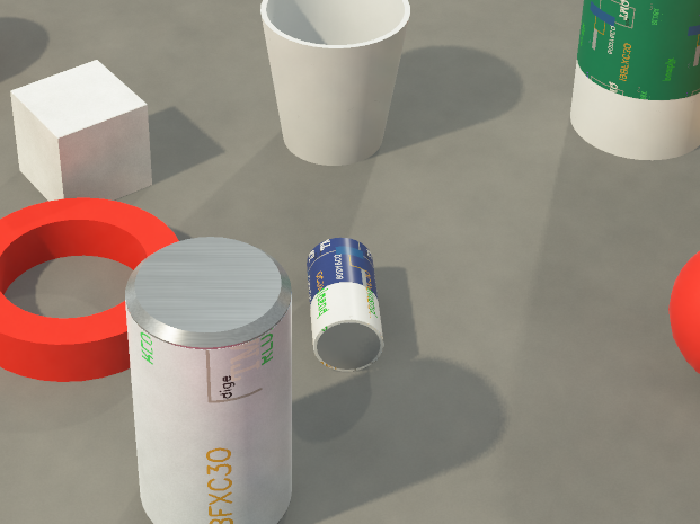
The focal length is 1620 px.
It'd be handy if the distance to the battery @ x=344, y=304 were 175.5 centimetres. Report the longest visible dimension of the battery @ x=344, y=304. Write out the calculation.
Depth ≈ 77.9 cm
Edges: (339, 237), (350, 370)
Span in the image = √((350 − 339)² + (370 − 237)²) = 133 px
Physical span = depth × span in the image ÷ focal length = 77.9 × 133 ÷ 1620 = 6.4 cm
